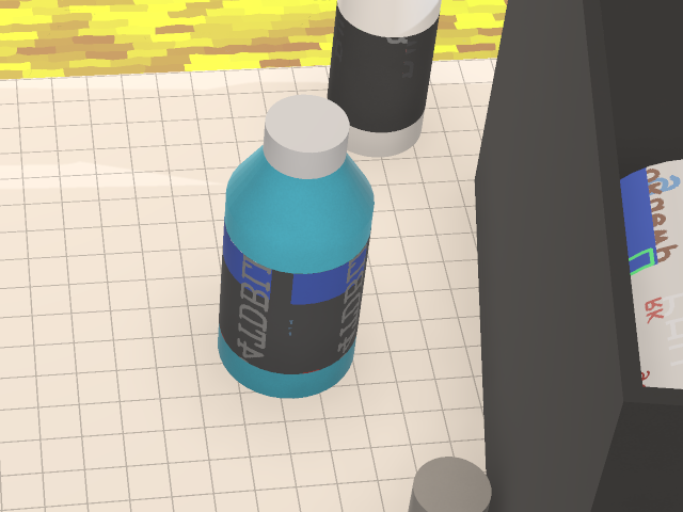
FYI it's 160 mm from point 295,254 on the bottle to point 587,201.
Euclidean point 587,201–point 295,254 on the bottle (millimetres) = 160
